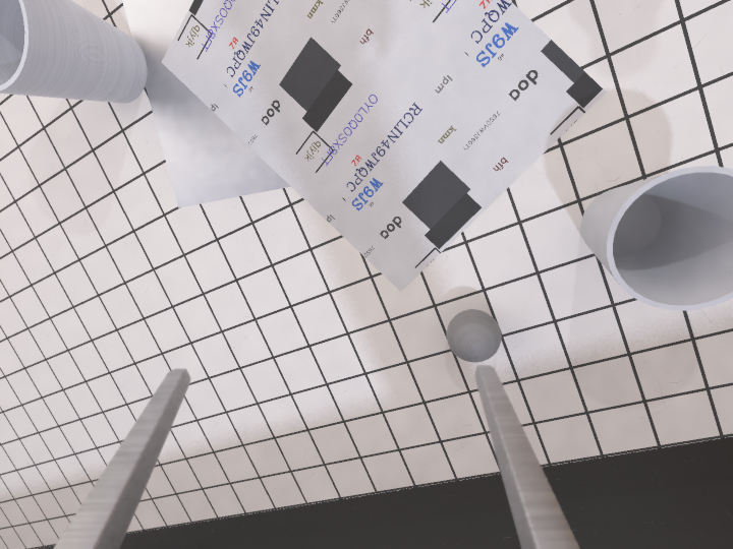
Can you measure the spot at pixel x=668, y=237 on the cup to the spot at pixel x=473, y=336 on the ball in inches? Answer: Approx. 5.9 inches
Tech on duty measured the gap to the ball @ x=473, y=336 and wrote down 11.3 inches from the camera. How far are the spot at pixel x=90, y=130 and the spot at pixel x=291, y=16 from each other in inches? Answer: Approx. 9.5 inches
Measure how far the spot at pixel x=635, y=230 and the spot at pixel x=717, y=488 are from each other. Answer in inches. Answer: Approx. 13.5 inches
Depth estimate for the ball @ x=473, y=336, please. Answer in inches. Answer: 11.3 inches
